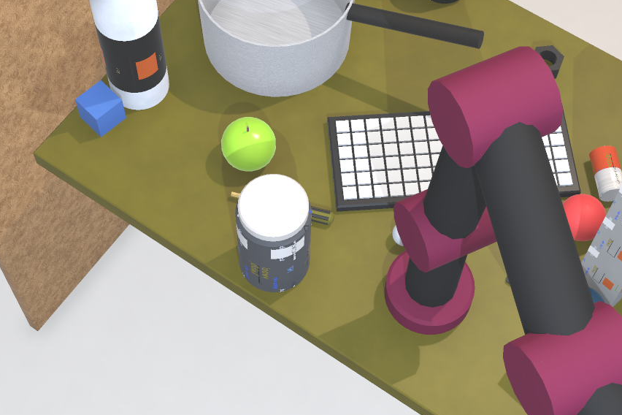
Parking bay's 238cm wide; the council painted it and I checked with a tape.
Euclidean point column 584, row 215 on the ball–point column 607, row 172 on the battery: 9cm
